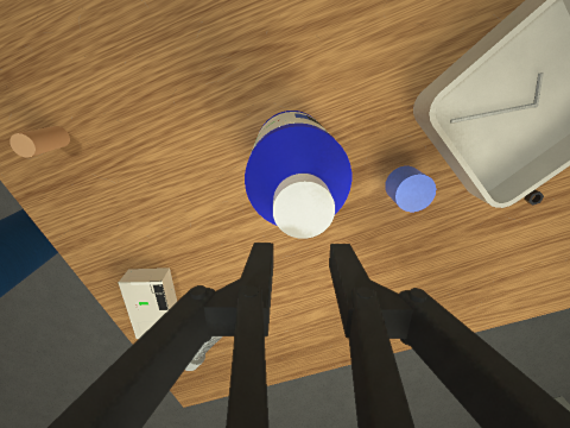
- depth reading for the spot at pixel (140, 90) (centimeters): 25.2
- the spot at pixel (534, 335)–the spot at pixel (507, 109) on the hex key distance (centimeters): 179.7
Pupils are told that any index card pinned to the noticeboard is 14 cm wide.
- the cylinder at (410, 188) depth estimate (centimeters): 26.5
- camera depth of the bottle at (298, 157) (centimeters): 15.6
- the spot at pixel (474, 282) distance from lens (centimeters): 34.5
